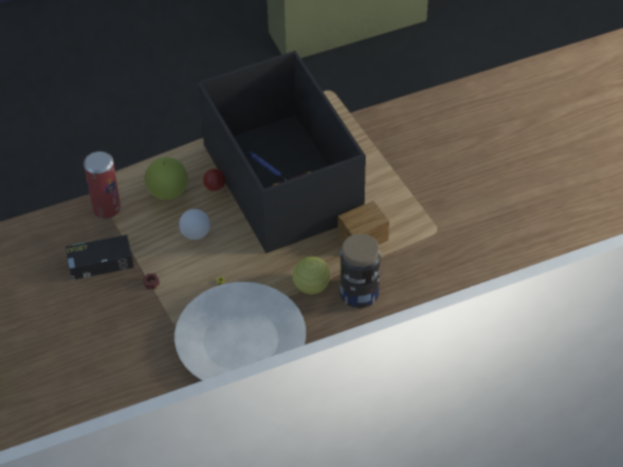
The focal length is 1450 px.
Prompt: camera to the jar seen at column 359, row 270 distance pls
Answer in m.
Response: 2.5 m

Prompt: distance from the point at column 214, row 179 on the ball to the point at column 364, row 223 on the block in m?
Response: 0.3 m

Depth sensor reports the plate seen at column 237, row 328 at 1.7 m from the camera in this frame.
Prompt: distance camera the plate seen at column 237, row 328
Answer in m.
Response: 1.7 m

